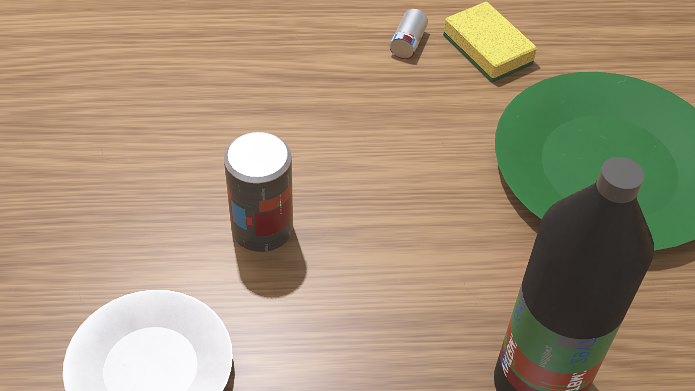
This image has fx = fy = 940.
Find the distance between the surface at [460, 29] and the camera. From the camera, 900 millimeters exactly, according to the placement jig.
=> The depth is 900 millimeters.
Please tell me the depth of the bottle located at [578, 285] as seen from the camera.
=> The camera is 537 millimeters from the bottle located at [578, 285].
